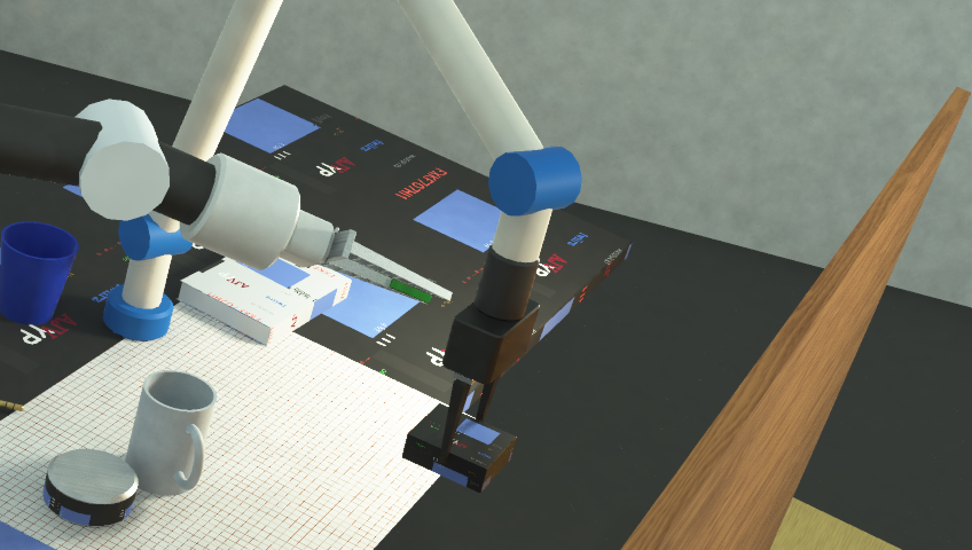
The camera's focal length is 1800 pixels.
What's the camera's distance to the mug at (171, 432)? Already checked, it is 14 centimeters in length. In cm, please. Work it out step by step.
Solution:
Actual size = 14.0 cm (given)
Opposite edges: (156, 494), (185, 373)
Apparent size = √((185 − 156)² + (494 − 373)²) = 124 px
Distance from the camera = focal length × actual size ÷ apparent size = 1800 × 14.0 ÷ 124 = 203.2 cm
